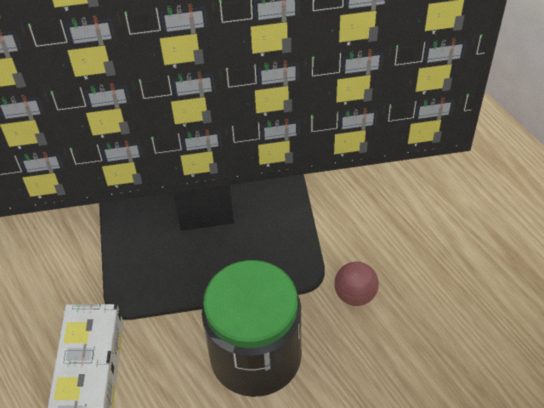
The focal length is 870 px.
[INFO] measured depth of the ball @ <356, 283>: 81.5 cm
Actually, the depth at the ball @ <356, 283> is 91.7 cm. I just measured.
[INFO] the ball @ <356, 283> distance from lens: 91.7 cm
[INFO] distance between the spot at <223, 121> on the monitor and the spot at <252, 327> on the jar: 20.2 cm
